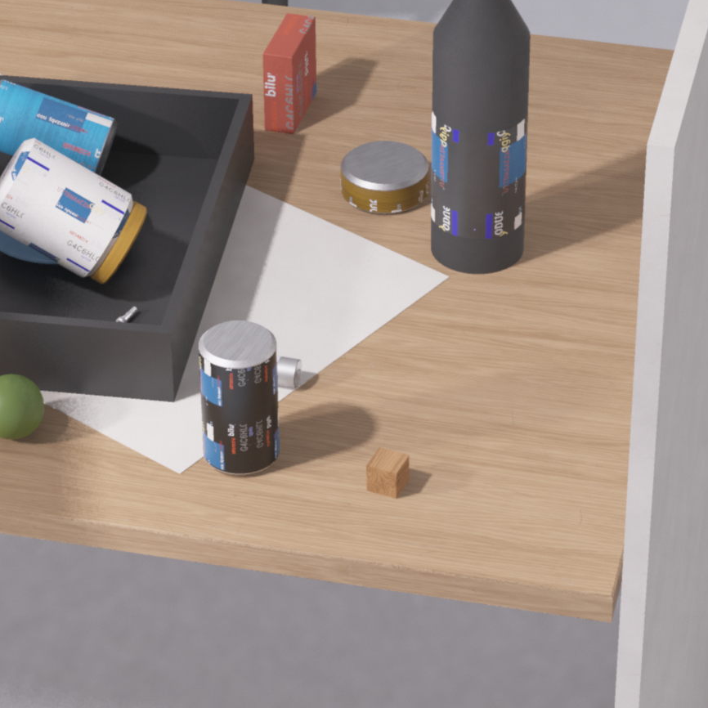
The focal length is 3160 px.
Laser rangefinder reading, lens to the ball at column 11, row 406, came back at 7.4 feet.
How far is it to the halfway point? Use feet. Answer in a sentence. That would be 3.7 feet.
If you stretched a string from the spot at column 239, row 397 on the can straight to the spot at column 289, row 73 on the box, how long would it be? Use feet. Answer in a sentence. I get 1.5 feet.
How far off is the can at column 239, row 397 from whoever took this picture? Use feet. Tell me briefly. 7.2 feet from the camera.
